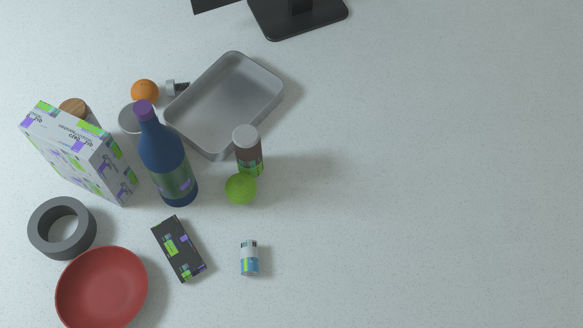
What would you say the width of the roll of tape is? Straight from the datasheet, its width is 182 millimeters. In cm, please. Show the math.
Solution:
Actual size = 18.2 cm (your figure)
There's nothing to calculate: the width is 18.2 cm.
